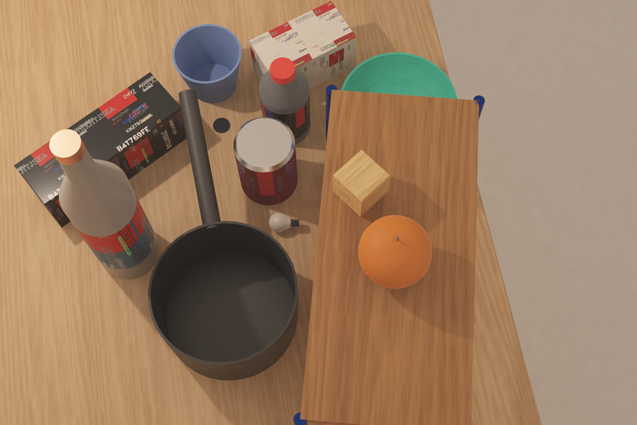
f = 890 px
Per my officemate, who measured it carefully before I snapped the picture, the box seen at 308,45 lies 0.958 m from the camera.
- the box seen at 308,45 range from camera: 0.958 m.
